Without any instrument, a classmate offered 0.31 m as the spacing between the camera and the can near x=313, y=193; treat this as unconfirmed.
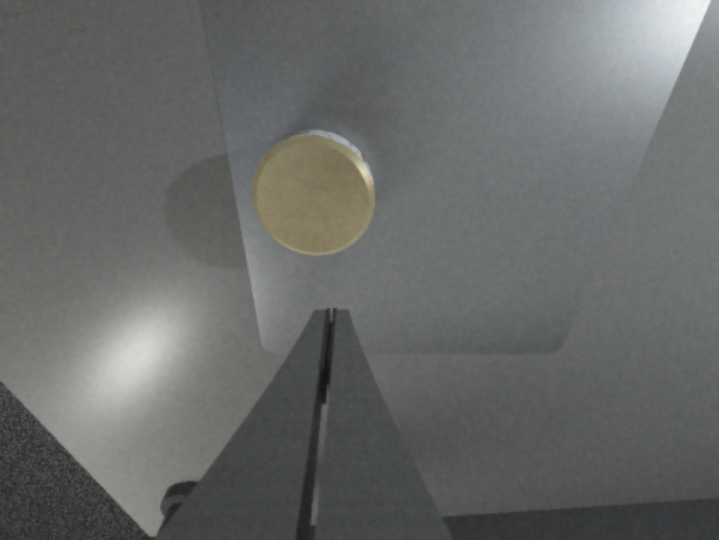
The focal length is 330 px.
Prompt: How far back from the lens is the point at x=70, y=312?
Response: I'd estimate 0.316 m.

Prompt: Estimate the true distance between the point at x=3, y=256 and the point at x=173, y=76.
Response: It's about 0.228 m.

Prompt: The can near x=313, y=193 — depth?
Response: Roughly 0.223 m.

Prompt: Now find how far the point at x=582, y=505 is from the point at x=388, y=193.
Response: It comes to 0.577 m.

